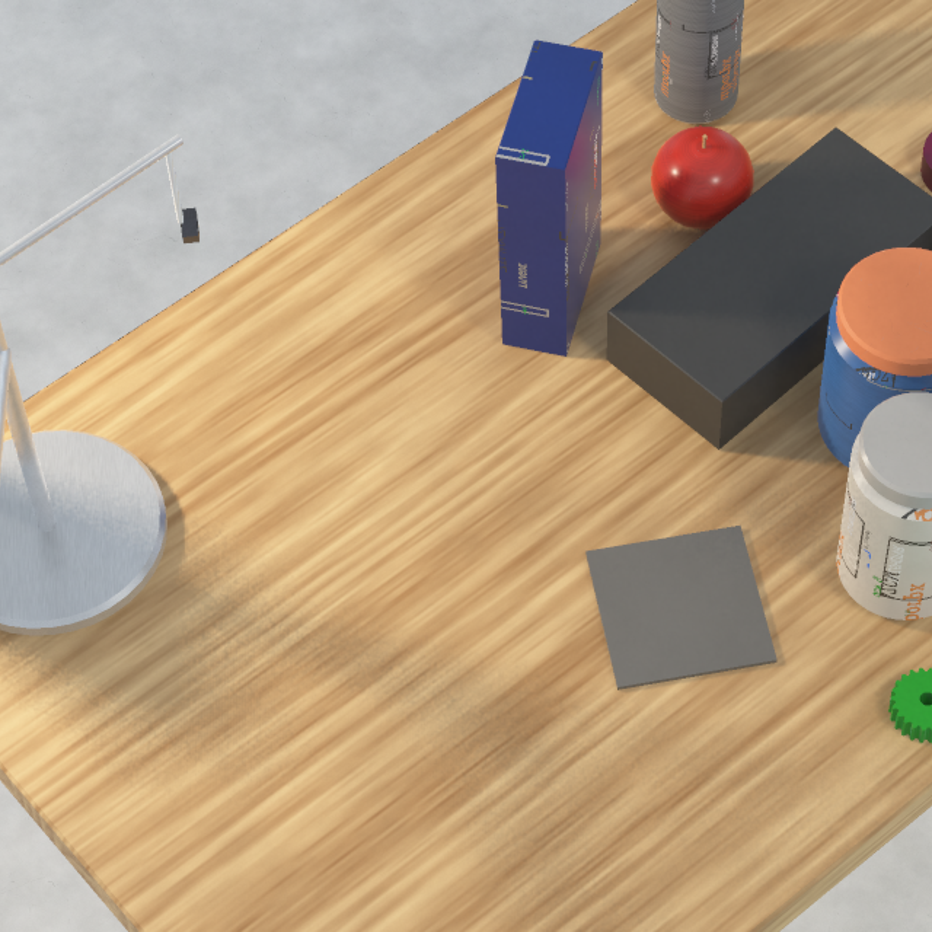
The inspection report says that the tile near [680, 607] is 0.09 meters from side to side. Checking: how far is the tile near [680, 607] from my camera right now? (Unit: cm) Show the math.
Actual span = 9.0 cm (from the question)
Edge pixels: (601, 620), (758, 593)
Apparent span = sqrt((758 - 601)^2 + (620 - 593)^2) = 159 px
Focal length ≈ 2890 px
Distance from the camera = focal length * actual span / apparent span = 2890 * 9.0 / 159 = 163.6 cm
